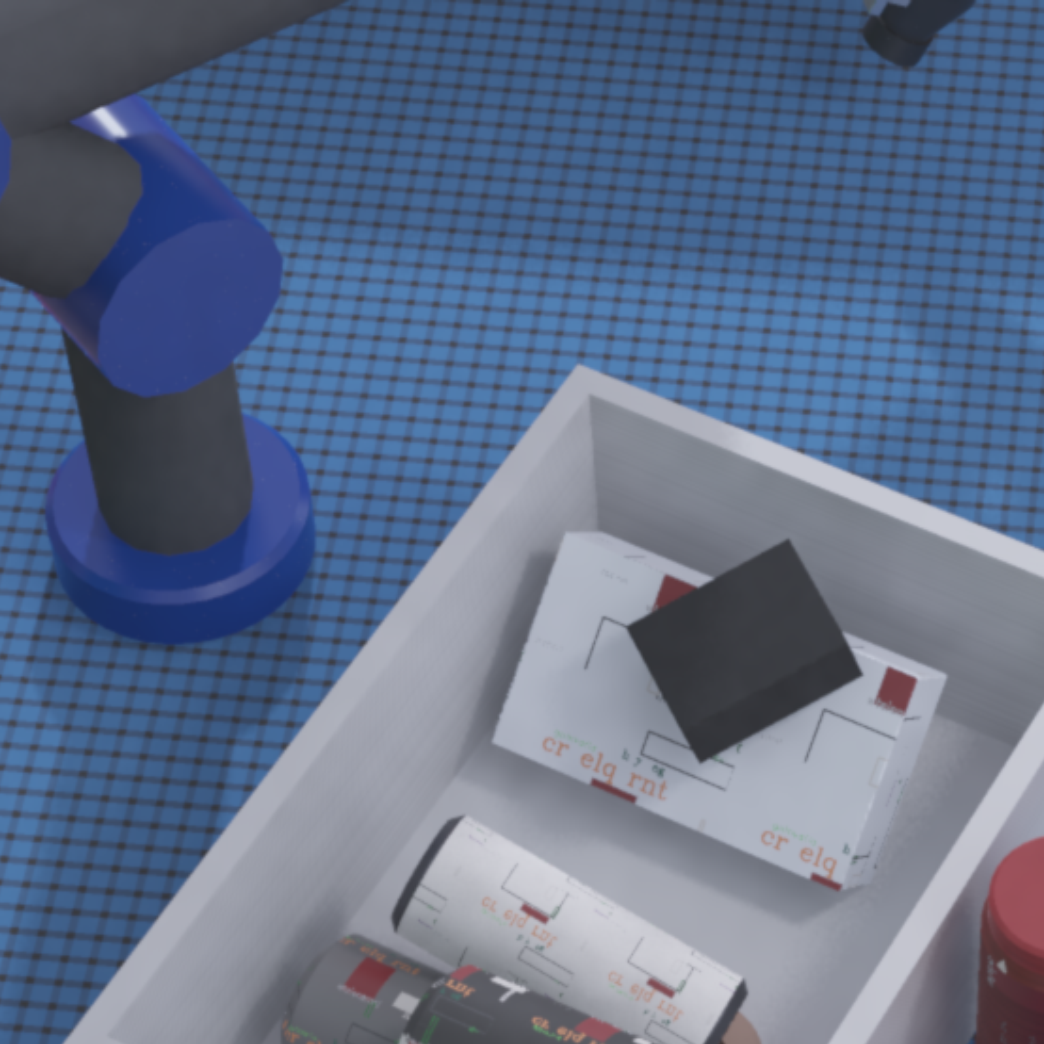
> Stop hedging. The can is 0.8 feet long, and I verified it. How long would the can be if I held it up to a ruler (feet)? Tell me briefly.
The true length of the can, not its pixel size, is 0.8 feet.
